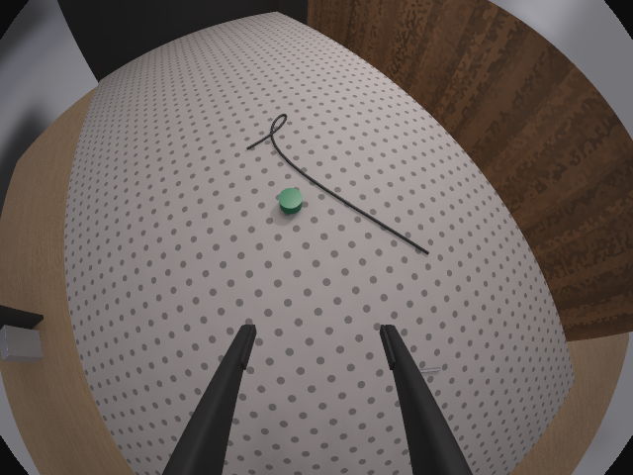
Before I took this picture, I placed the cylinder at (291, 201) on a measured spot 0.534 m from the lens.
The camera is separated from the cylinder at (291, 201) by 0.534 m.
